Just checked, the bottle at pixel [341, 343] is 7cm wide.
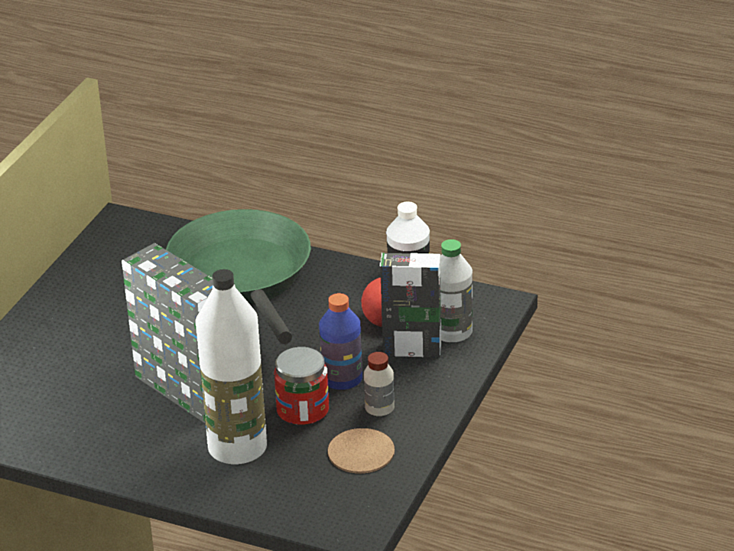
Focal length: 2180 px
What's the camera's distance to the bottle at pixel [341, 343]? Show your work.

Physical size ≈ 7.0 cm (as stated)
Endpoints: (320, 342), (360, 340)
Size in the image = sqrt((360 - 320)^2 + (342 - 340)^2) = 40 px
Depth = focal length * physical size / size in the image = 2180 * 7.0 / 40 = 381.5 cm
